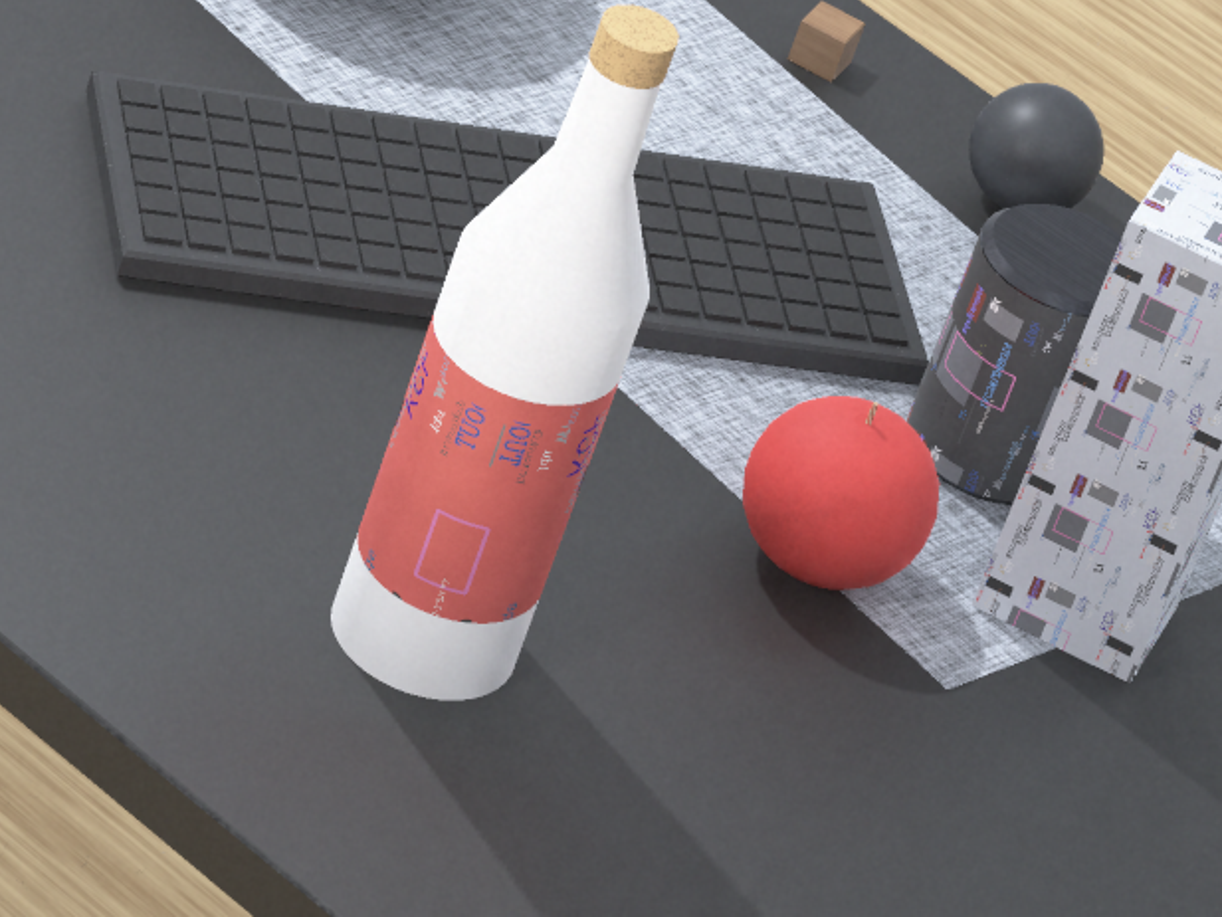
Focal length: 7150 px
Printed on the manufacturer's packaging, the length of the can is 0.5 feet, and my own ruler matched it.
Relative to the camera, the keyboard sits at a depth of 12.1 feet.
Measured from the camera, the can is 11.7 feet away.
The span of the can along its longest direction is 0.5 feet.
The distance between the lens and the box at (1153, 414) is 11.3 feet.
